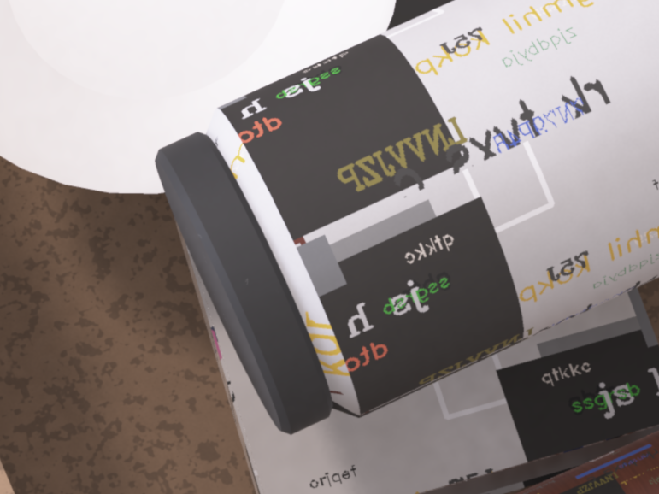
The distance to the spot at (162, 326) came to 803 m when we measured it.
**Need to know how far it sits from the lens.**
It looks closer to 803mm, so I'd double-check that 803 m.

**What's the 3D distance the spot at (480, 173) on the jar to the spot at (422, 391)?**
Around 137mm, point to point.

